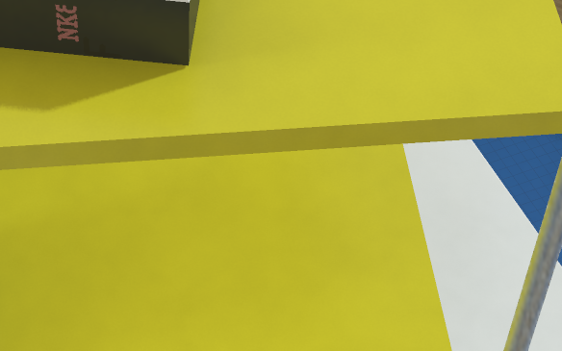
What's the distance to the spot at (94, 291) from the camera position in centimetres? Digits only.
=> 70.1
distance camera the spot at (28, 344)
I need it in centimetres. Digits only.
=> 68.1
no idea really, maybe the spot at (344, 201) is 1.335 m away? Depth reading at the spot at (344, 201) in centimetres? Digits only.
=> 74.3
